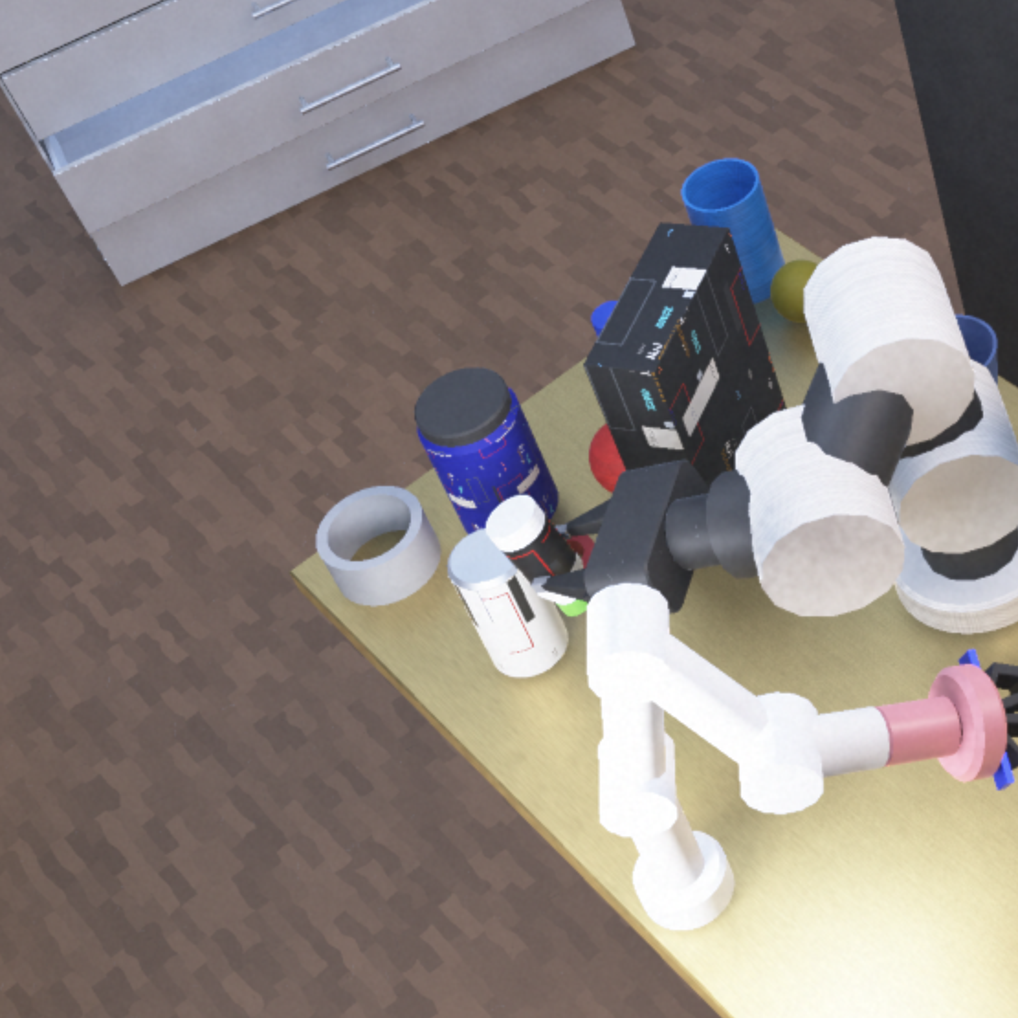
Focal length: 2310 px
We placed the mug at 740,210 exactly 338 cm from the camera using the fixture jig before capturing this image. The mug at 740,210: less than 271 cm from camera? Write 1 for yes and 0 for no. 0
